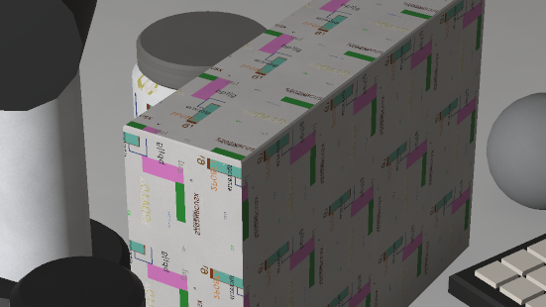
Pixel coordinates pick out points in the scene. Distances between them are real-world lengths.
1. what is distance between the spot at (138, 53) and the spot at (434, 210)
Looks like 6.9 inches.
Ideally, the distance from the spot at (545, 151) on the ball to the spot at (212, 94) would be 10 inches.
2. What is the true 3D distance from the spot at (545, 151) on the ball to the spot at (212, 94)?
10.1 inches or so.
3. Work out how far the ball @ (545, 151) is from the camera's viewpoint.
Around 36.9 inches.
